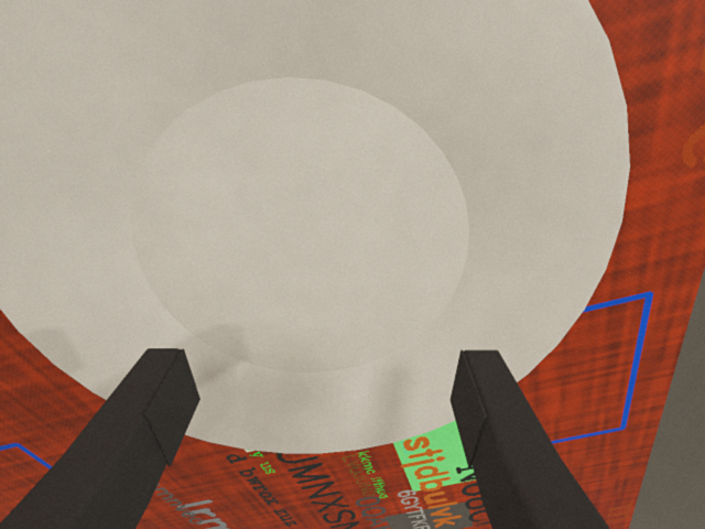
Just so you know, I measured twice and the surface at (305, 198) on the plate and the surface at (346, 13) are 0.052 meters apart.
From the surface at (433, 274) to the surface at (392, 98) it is 0.065 meters.
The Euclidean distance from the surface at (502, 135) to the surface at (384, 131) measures 0.034 meters.
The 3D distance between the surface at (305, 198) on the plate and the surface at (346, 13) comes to 0.052 meters.
